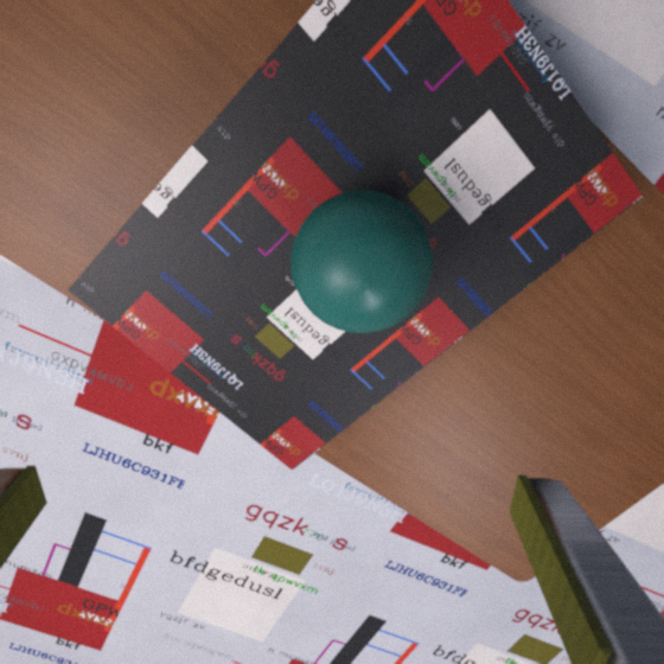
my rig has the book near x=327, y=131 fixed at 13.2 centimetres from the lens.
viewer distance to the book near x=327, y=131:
13.2 centimetres
